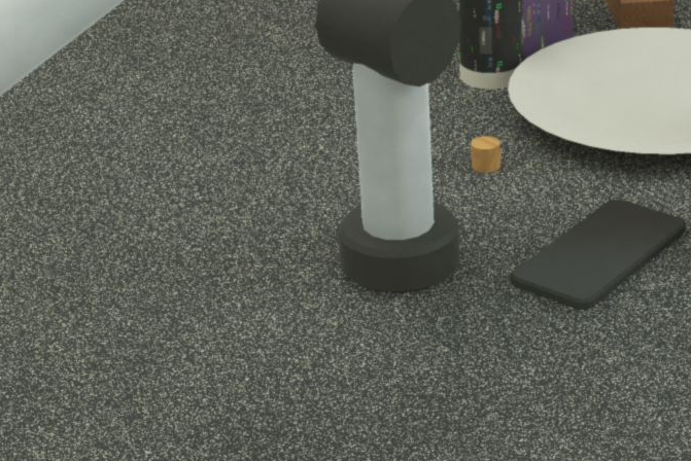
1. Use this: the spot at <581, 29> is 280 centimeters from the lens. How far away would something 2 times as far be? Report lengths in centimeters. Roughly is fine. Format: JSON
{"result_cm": 560}
